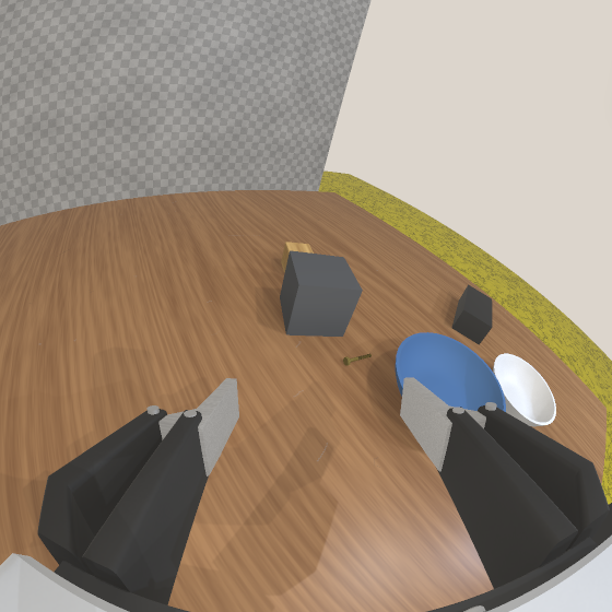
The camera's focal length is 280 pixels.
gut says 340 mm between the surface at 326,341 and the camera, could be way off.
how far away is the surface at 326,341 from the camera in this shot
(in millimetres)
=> 245
